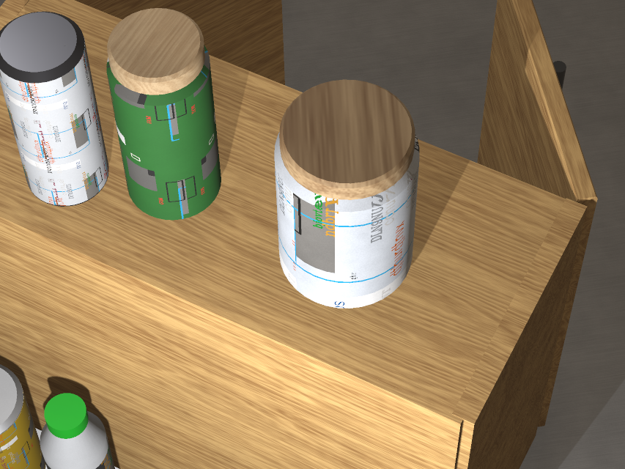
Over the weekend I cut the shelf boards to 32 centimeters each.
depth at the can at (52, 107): 97 centimeters
